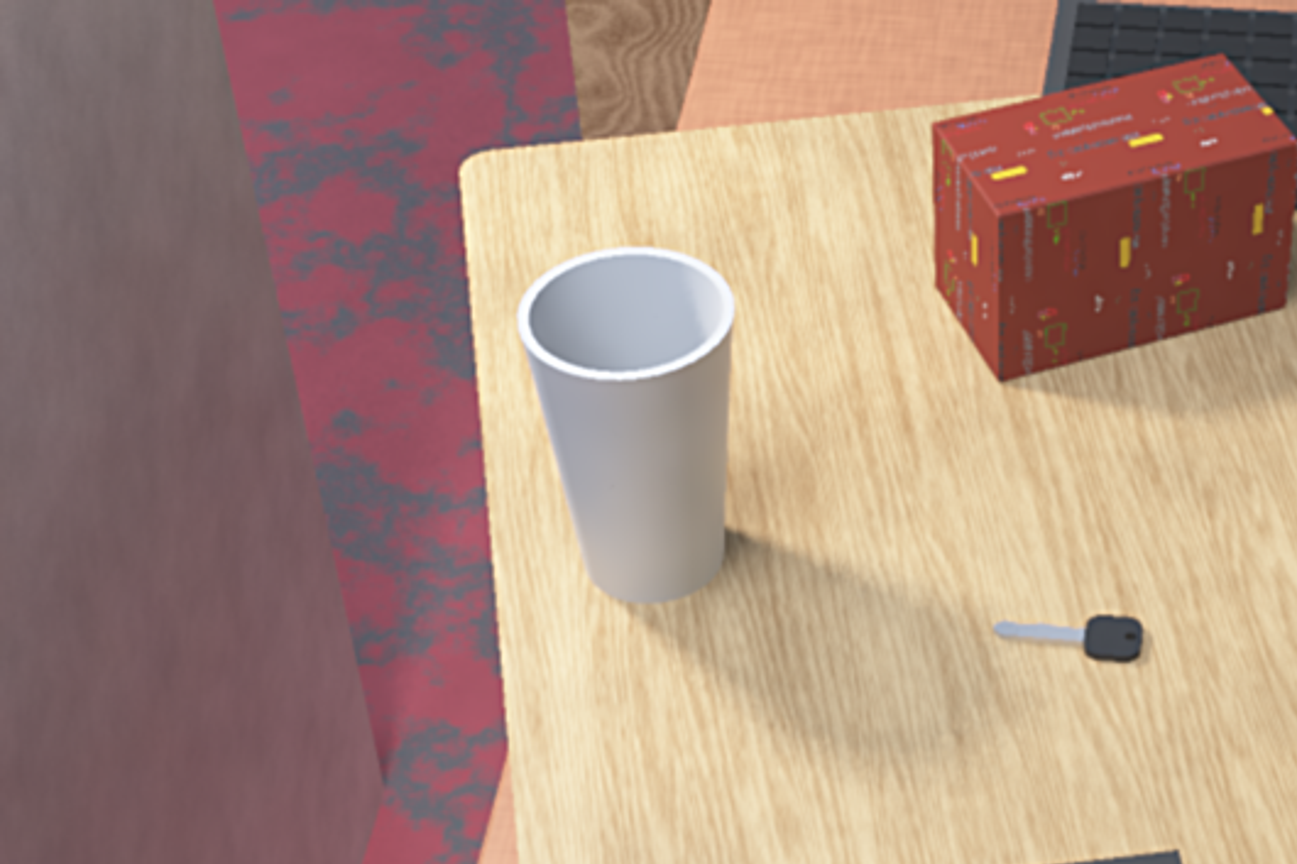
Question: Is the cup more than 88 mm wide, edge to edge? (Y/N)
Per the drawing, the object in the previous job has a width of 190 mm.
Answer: N.

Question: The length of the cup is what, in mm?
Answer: 120

